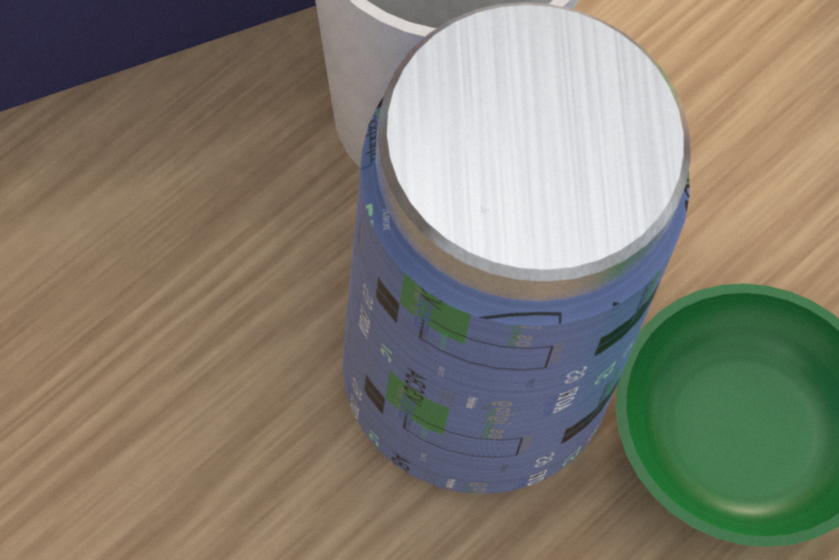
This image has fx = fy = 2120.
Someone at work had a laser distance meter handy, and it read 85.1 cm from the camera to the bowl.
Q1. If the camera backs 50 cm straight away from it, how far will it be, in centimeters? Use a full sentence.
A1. That comes to 135.1 cm.

